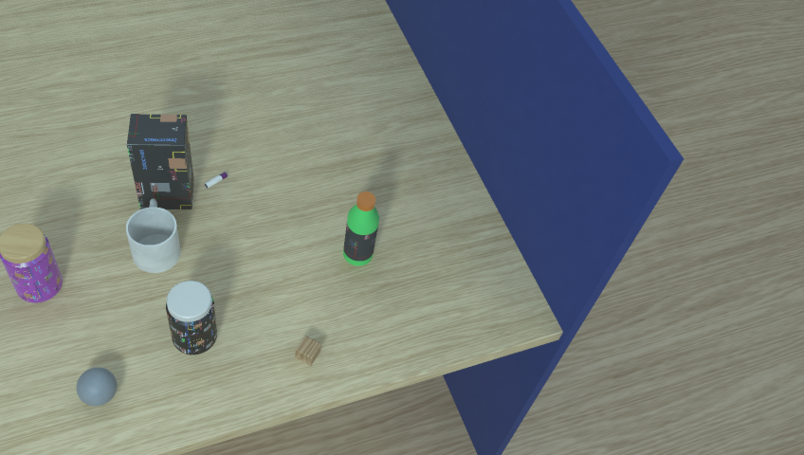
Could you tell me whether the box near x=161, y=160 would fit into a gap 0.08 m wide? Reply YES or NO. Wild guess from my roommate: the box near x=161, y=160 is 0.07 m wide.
NO
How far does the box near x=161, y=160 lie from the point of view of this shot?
Approximately 1.36 m.
